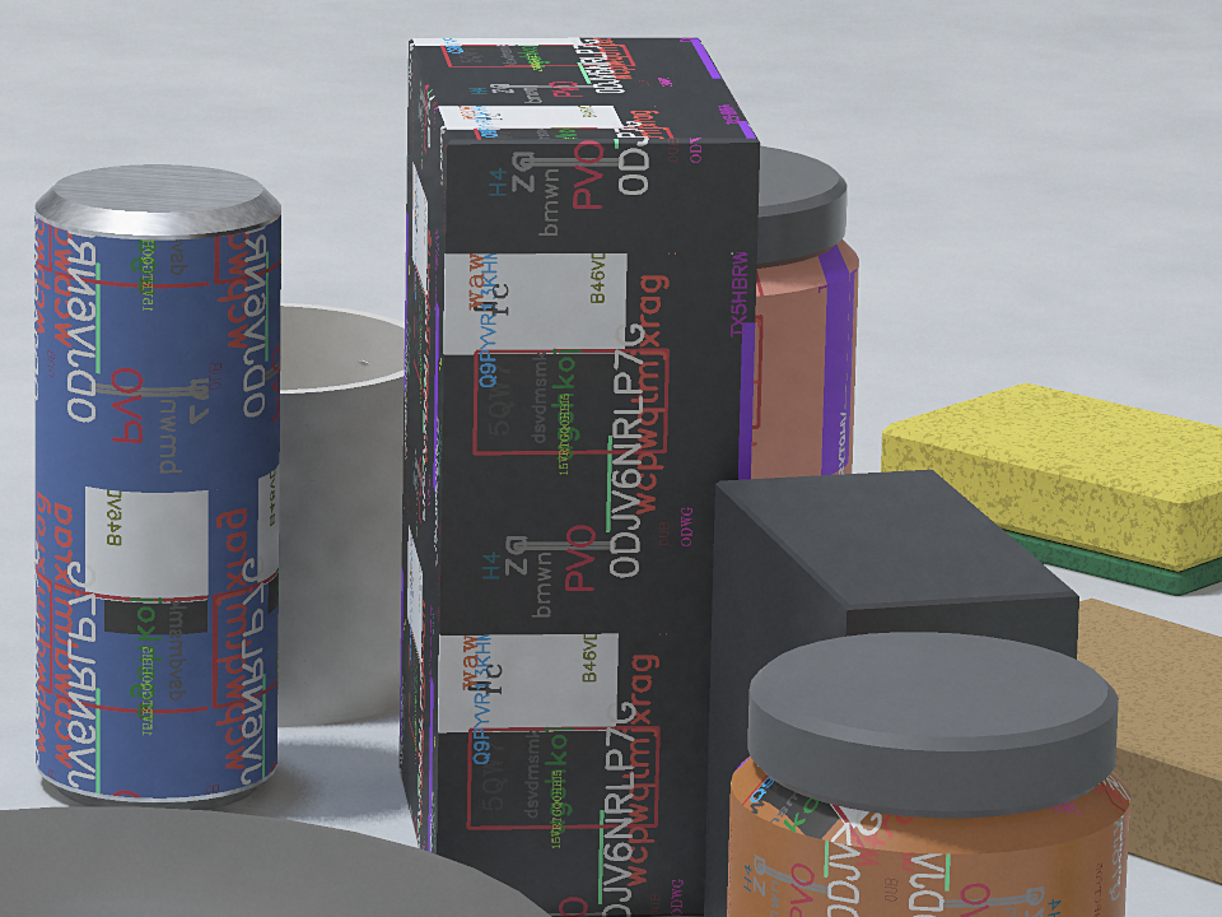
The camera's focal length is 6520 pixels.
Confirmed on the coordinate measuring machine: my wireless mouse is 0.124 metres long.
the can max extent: 0.139 metres.
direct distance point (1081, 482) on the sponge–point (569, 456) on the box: 0.298 metres.
